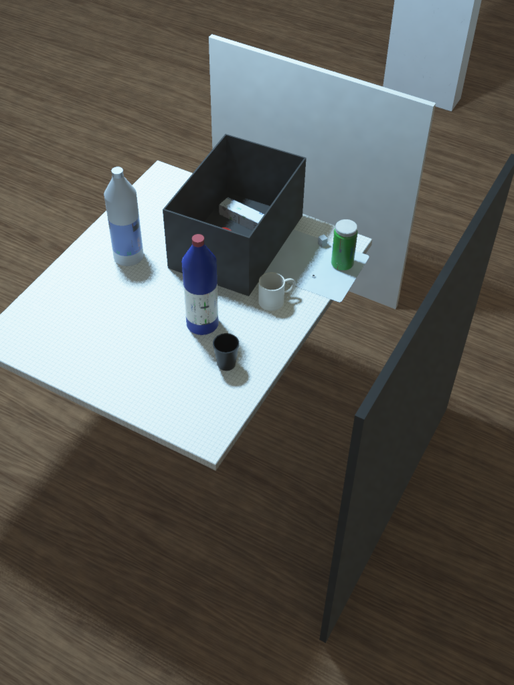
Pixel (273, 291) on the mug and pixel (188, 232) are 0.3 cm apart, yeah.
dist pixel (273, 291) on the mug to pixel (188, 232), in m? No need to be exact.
That 0.3 cm doesn't fit this picture. I'd estimate 0.3 metres.
